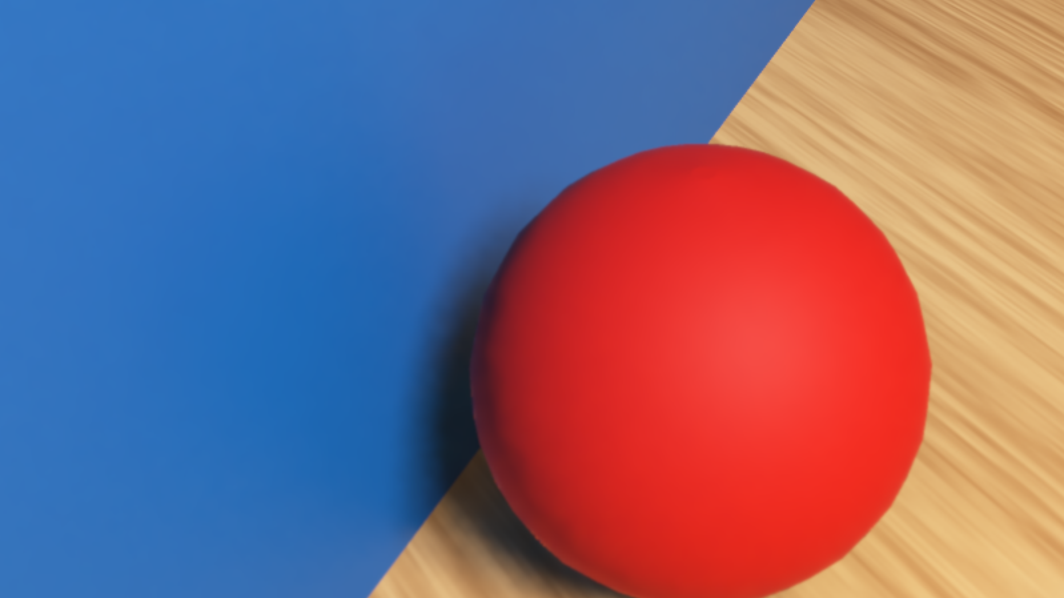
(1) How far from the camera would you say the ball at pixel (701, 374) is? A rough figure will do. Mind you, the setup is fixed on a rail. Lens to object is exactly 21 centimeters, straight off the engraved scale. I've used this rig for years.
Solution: 21 centimeters
